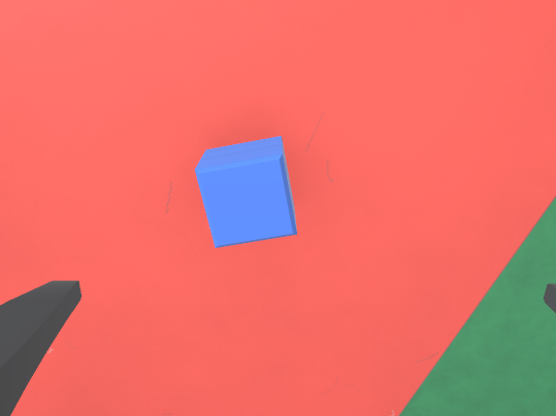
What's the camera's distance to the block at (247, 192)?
14.1 centimeters.
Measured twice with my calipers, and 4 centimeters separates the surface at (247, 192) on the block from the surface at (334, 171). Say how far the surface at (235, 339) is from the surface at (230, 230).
6.8 centimeters.
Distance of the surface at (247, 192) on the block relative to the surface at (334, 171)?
4 centimeters.
